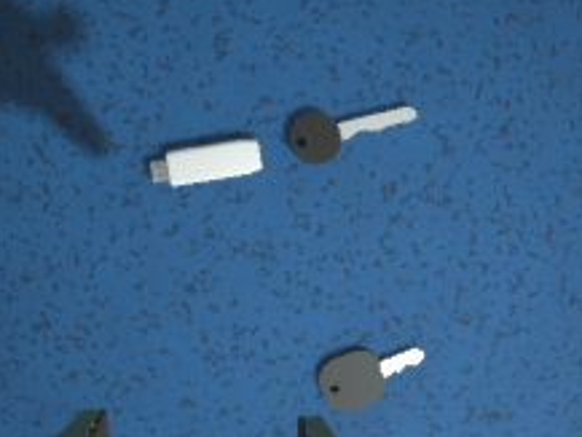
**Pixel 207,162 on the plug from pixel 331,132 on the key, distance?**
5 cm

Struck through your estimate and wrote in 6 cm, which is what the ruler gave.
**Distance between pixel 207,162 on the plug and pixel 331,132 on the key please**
Straight line: 6 cm.

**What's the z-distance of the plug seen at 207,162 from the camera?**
The depth is 23 cm.

